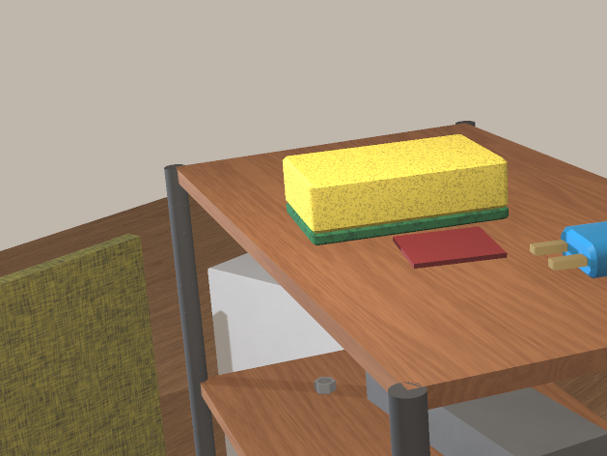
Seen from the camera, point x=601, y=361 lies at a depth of 0.459 m.
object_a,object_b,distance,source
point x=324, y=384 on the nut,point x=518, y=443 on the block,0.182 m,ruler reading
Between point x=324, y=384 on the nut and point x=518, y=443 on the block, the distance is 0.182 m.
